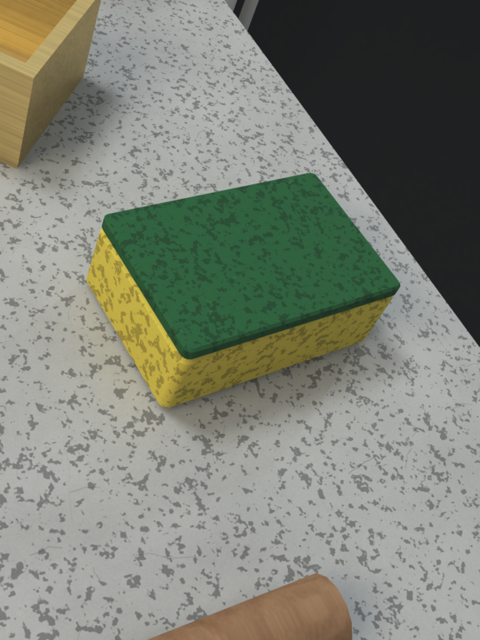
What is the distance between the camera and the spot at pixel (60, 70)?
About 390 mm from the camera.
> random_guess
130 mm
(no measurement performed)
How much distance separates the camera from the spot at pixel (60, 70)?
I'd estimate 390 mm.
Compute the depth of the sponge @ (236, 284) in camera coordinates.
It's about 335 mm away.
